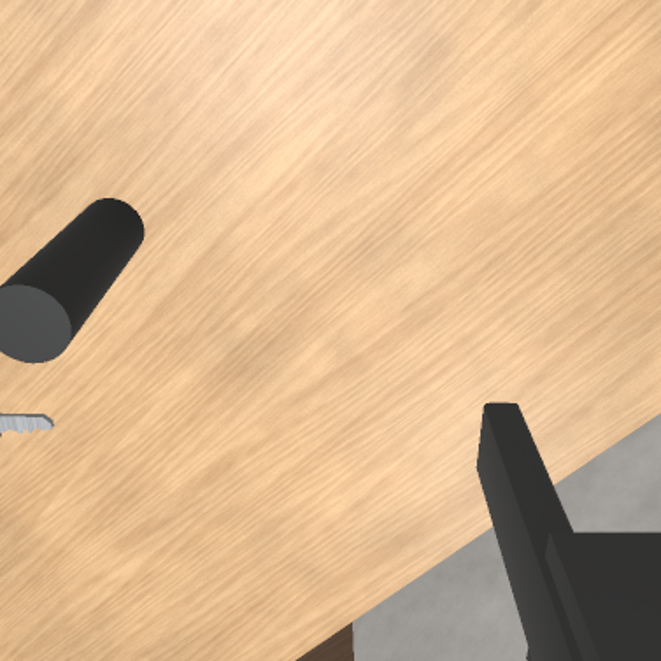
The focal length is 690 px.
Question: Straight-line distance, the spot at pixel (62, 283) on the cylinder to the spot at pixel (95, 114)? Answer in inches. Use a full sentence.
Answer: The vector from the spot at pixel (62, 283) on the cylinder to the spot at pixel (95, 114) has a length of 3 inches.

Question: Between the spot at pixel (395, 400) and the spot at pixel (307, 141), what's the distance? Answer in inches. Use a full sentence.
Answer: Between the spot at pixel (395, 400) and the spot at pixel (307, 141), the distance is 4.1 inches.

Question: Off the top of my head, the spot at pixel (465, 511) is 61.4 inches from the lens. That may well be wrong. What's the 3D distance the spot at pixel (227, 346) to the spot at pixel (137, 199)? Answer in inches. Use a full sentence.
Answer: Measured point to point, the spot at pixel (227, 346) and the spot at pixel (137, 199) are 2.4 inches apart.

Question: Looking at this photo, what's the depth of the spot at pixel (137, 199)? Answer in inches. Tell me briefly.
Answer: The depth of the spot at pixel (137, 199) is 9.2 inches.

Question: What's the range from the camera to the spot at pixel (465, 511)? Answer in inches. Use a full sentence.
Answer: The scene depth at the spot at pixel (465, 511) is 11.6 inches.

